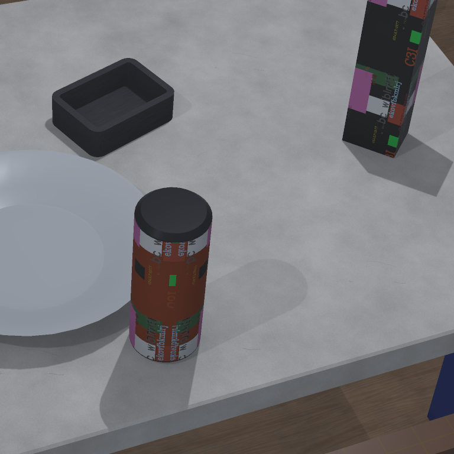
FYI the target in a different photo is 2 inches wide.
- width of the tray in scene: 3.9 inches
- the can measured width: 2 inches
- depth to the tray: 47.4 inches
